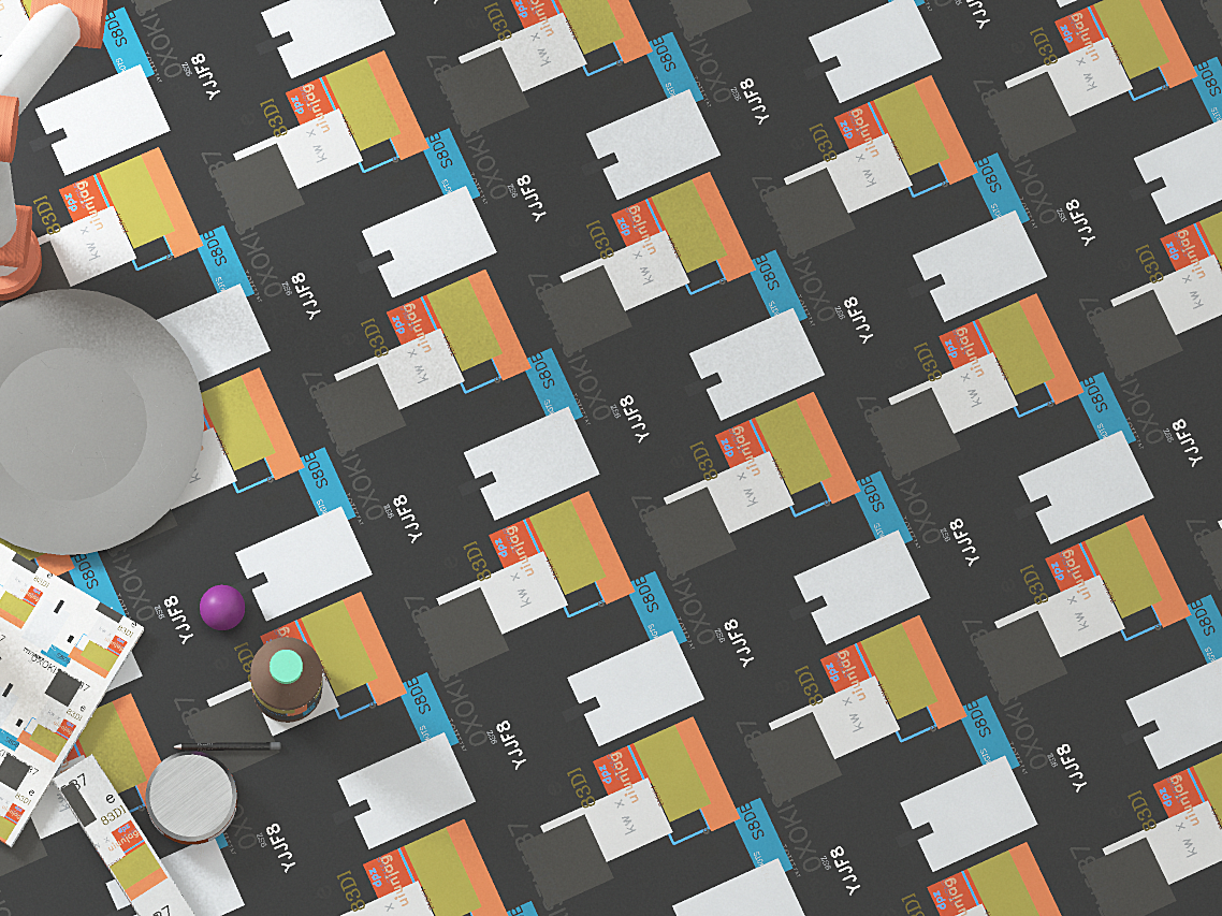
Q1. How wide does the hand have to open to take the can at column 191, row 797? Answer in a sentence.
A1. For the can at column 191, row 797, the width is 0.3 feet.

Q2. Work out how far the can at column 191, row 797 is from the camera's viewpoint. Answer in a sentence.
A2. Along the camera's viewing axis, the can at column 191, row 797 is 16 feet out.

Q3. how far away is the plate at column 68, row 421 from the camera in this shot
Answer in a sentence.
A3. Relative to the camera, the plate at column 68, row 421 sits at a depth of 16.3 feet.

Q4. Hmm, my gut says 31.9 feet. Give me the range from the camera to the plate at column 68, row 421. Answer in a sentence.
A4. The camera sees the plate at column 68, row 421 at a depth of 16.3 feet.

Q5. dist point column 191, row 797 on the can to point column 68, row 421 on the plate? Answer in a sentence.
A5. The direct distance between point column 191, row 797 on the can and point column 68, row 421 on the plate works out to 1.3 feet.

